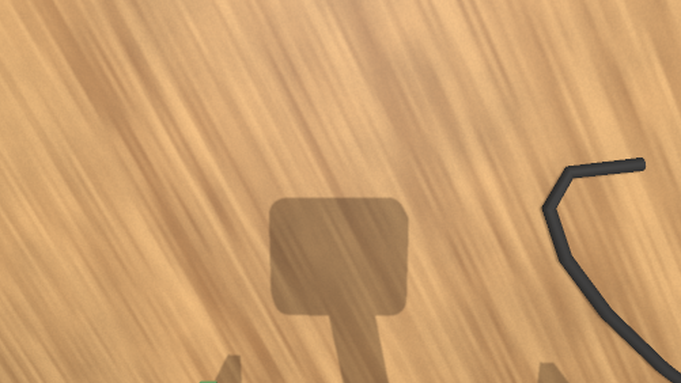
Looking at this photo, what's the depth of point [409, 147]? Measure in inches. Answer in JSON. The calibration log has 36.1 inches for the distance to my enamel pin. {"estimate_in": 6.4}
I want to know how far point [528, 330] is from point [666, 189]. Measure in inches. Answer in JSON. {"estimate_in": 2.5}
